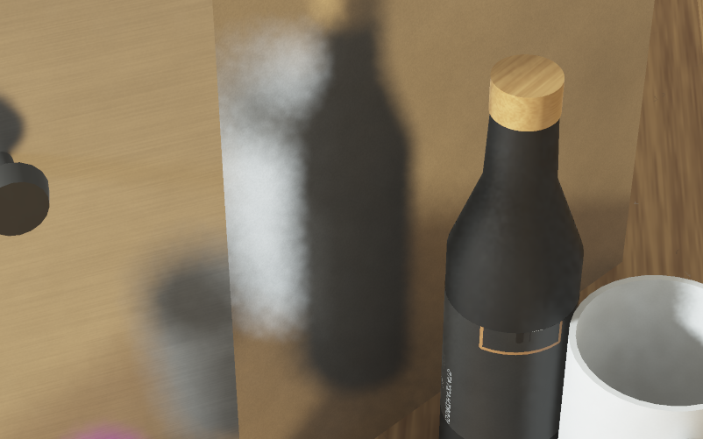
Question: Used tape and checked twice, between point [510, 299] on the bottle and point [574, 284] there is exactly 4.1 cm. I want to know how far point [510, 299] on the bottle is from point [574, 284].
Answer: 4.1 cm

